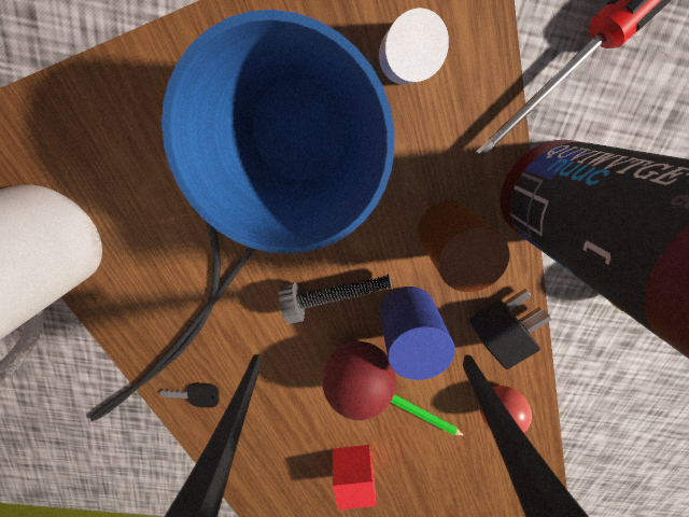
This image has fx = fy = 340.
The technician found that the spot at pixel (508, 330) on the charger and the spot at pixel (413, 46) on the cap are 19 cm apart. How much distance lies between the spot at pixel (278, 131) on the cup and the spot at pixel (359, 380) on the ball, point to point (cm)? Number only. 17
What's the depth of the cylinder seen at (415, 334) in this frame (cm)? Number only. 22
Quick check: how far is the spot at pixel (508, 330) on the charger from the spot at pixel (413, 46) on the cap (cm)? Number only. 19
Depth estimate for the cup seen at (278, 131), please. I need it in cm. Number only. 21
